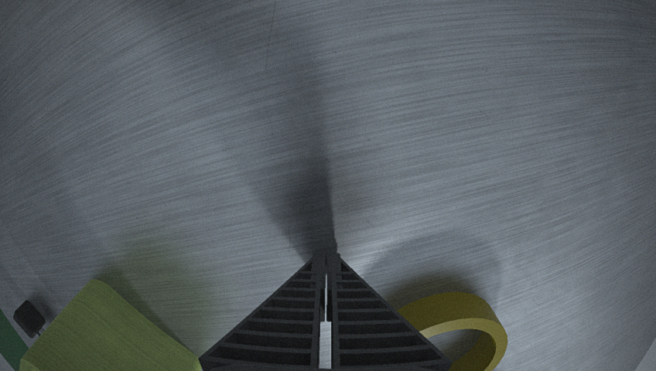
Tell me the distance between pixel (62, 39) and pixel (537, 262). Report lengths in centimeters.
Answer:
32.2
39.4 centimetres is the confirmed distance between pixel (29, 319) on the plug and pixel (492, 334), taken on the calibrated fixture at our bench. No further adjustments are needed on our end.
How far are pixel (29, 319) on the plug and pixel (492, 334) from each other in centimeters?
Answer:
39.4
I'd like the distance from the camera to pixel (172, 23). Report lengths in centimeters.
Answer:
11.5
